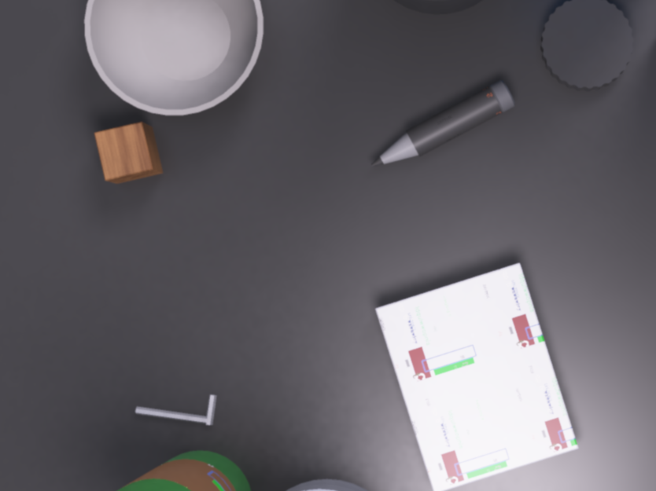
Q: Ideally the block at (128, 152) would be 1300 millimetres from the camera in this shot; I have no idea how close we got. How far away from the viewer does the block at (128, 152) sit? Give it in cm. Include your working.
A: True size ≈ 3.1 cm
Edges: (101, 159), (157, 146)
Size in pixels = √((157 - 101)² + (159 - 146)²) = 57 px
Focal length ≈ 1410 px
Distance = focal length × true size / size in pixels = 1410 × 3.1 / 57 = 76.7 cm
